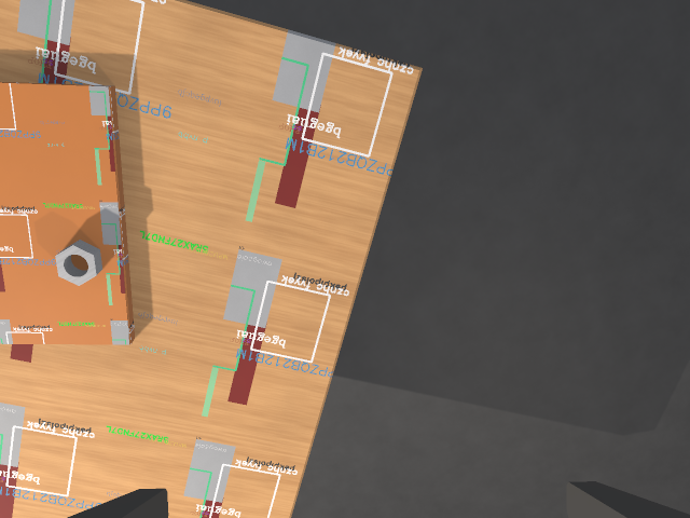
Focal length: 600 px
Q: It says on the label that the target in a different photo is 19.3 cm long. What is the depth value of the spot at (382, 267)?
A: 119 cm
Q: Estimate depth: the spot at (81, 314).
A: 44 cm
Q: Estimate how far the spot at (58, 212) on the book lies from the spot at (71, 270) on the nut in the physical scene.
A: 4.1 cm
